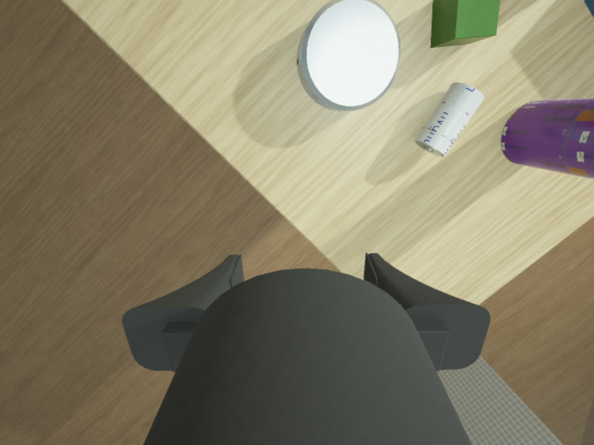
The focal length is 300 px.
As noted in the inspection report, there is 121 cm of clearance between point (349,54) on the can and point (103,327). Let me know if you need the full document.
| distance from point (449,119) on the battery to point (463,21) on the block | 6 cm. |
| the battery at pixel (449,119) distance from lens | 23 cm. |
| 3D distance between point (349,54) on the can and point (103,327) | 121 cm. |
